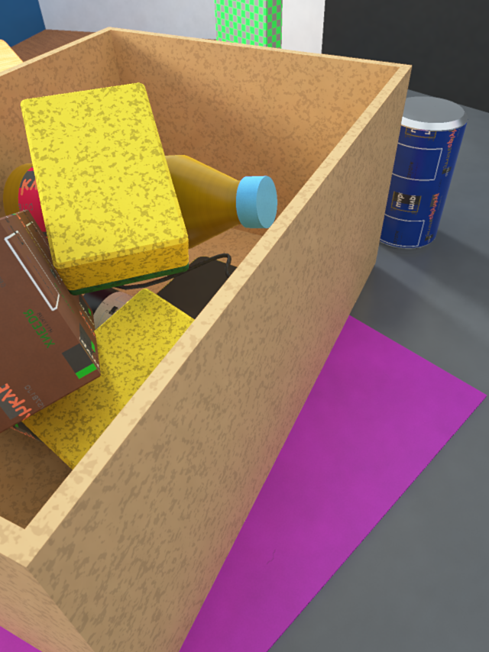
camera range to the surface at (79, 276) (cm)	25.3
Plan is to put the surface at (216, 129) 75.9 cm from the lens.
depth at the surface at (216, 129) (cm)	45.8
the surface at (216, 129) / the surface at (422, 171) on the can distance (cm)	18.1
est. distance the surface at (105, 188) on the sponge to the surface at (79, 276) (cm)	4.5
